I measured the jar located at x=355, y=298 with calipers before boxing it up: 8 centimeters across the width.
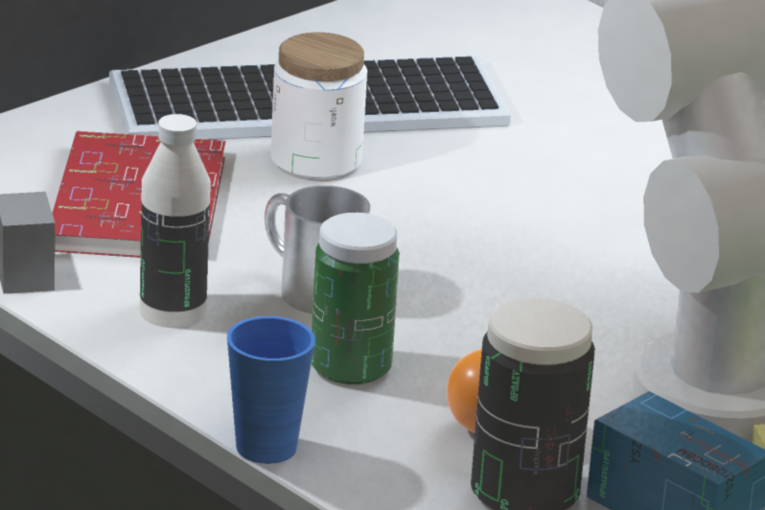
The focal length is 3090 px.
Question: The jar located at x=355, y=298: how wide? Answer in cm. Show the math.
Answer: Physical size ≈ 8.0 cm (your figure)
No estimate is needed, so the answer is 8.0 cm.
